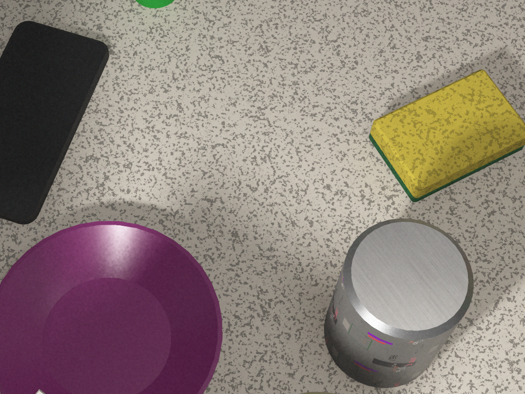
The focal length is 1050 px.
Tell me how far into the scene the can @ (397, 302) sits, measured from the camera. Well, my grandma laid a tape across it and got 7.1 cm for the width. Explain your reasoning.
True size = 7.1 cm, as given
Edges: (337, 283), (457, 324)
Size in pixels = sqrt((457 - 337)^2 + (324 - 283)^2) = 127 px
Distance = focal length * true size / size in pixels = 1050 * 7.1 / 127 = 58.7 cm
